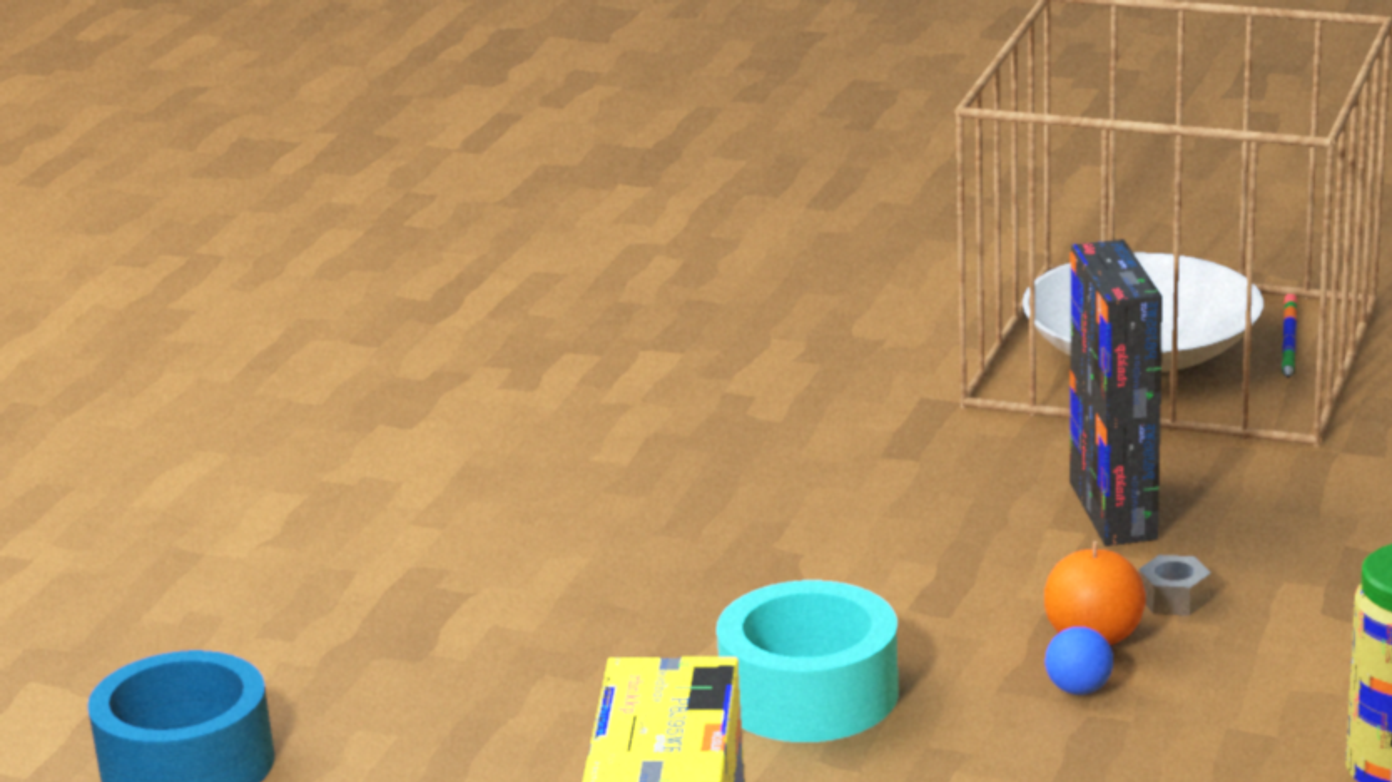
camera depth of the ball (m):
1.86
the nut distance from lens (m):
1.95
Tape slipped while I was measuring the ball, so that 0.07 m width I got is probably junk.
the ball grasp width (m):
0.04
